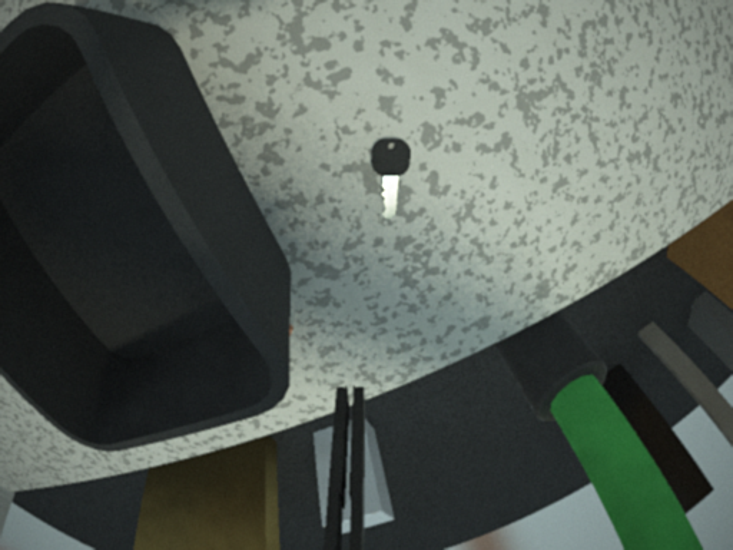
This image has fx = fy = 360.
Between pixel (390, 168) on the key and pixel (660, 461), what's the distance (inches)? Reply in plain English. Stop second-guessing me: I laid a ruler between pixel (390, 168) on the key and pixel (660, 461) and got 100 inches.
Measured point to point, pixel (390, 168) on the key and pixel (660, 461) are 100 inches apart.
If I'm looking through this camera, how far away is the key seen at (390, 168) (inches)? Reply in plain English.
The key seen at (390, 168) sits 8.9 inches from the camera.
